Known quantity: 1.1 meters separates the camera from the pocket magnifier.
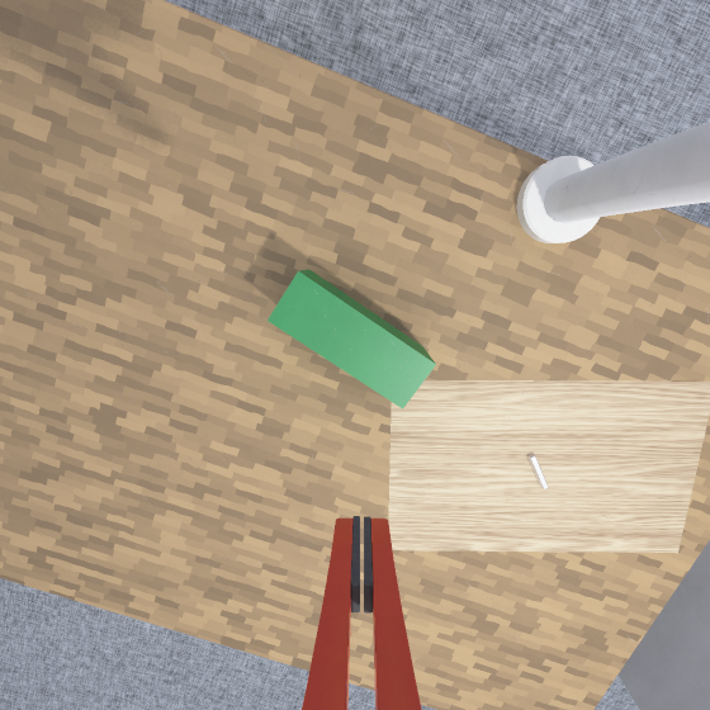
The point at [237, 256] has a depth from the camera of 0.465 meters.
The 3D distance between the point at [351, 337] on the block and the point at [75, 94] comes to 0.402 meters.
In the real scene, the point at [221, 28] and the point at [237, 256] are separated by 0.232 meters, point to point.
